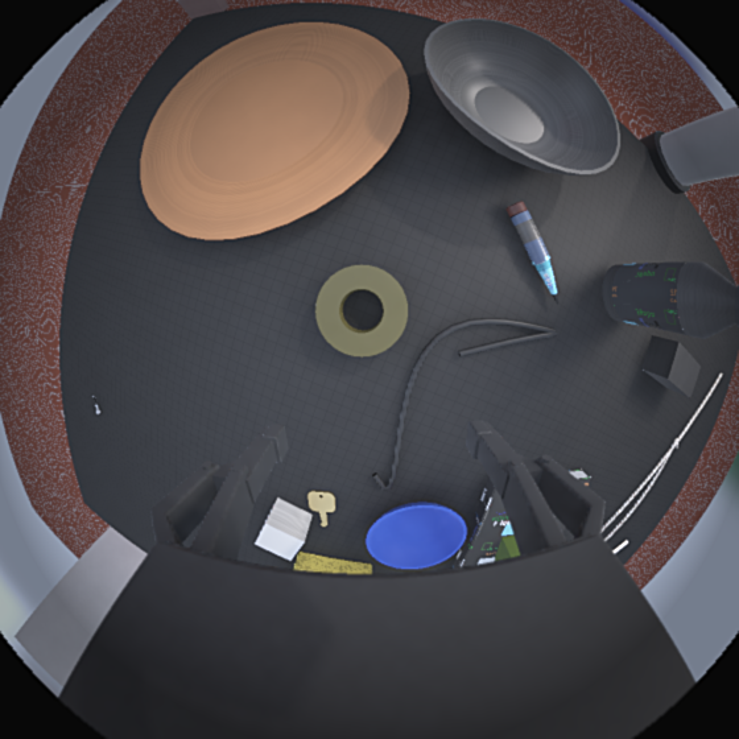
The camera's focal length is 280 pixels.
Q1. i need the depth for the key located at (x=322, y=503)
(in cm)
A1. 26.1

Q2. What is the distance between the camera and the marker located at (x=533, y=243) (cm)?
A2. 18.2

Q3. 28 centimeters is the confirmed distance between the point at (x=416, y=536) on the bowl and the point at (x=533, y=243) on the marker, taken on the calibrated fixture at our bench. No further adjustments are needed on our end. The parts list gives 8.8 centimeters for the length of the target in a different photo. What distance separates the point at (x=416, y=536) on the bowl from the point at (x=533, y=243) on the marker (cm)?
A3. 28

